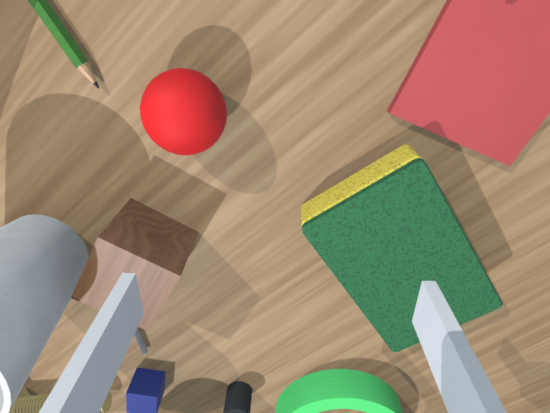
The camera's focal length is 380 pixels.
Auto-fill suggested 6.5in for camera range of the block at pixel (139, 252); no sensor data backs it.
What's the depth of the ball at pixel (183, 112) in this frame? about 6.4in
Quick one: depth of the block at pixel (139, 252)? about 7.5in
